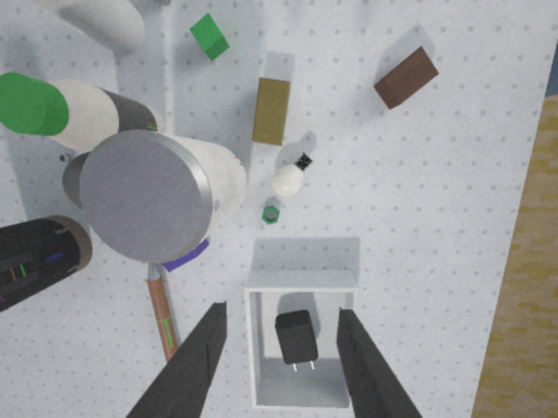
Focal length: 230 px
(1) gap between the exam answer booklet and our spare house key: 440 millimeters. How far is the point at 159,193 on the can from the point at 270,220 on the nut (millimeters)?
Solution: 124 millimetres
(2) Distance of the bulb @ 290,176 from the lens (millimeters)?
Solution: 201 millimetres
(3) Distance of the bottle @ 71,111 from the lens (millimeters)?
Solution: 135 millimetres
